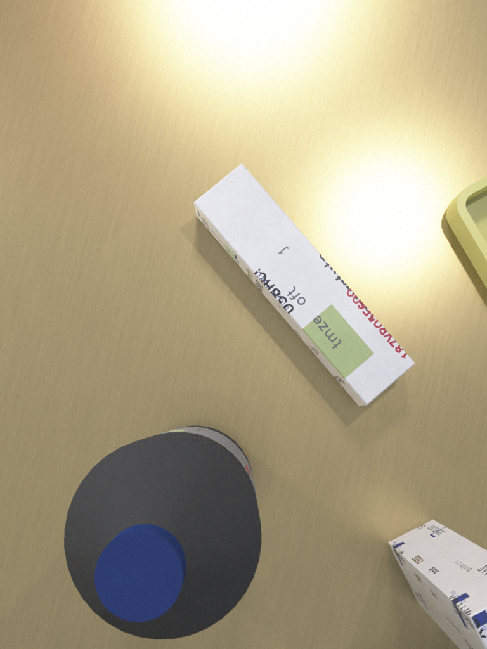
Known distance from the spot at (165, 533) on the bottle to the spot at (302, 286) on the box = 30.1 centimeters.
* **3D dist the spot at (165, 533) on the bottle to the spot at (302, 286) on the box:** 30.1 centimeters.
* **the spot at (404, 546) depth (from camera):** 52.5 centimeters.
